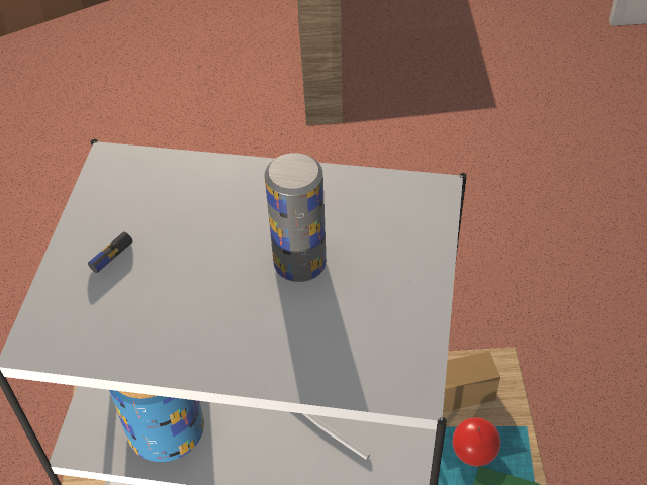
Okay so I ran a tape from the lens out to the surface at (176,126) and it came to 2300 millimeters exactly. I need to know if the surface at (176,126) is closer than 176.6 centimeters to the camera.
no
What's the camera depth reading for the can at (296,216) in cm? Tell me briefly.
The can at (296,216) is at a depth of 63.2 centimeters.
